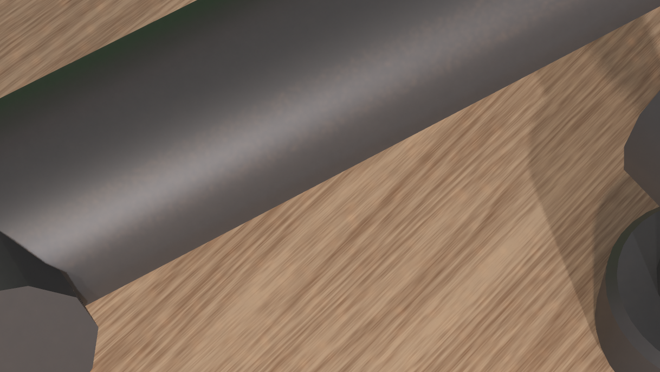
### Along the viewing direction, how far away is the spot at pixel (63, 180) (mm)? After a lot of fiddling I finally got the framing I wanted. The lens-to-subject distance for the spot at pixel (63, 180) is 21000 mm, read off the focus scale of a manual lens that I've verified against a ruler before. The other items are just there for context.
Roughly 325 mm. The 21000 mm figure must have the wrong number or unit.

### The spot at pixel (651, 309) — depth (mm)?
561 mm.

